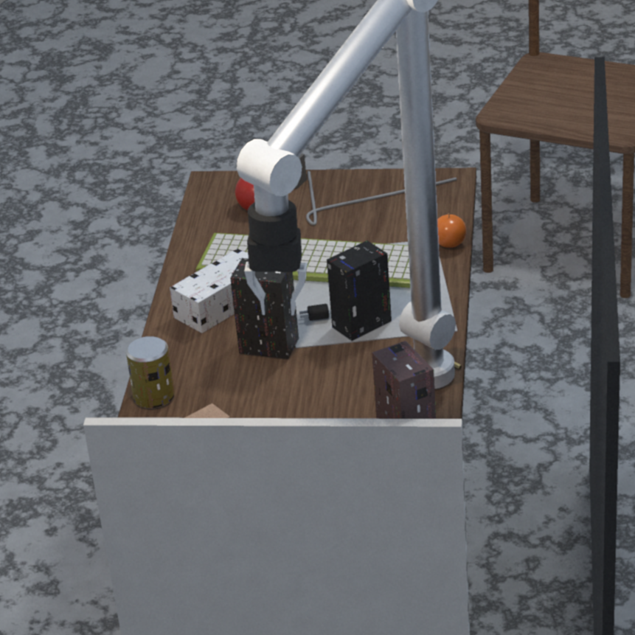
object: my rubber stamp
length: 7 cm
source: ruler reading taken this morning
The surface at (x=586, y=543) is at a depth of 419 cm.
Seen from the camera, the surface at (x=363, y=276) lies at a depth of 343 cm.
